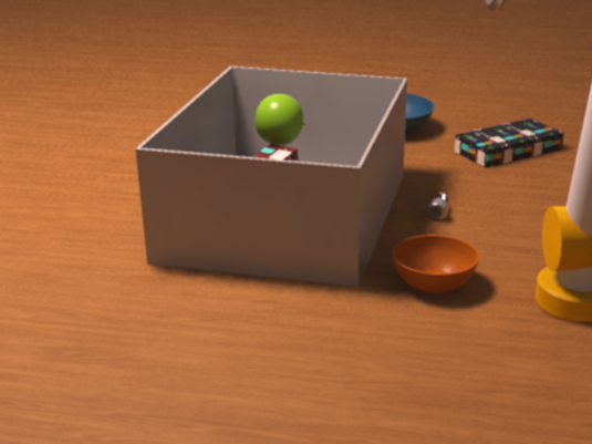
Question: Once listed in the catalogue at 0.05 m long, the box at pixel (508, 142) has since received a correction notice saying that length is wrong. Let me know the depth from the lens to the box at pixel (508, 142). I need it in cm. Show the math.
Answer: Physical size ≈ 19.1 cm
Opposite edges: (460, 153), (560, 131)
Apparent size = sqrt((560 - 460)^2 + (153 - 131)^2) = 102 px
Focal length ≈ 950 px
Depth = focal length * physical size / apparent size = 950 * 19.1 / 102 = 177.9 cm
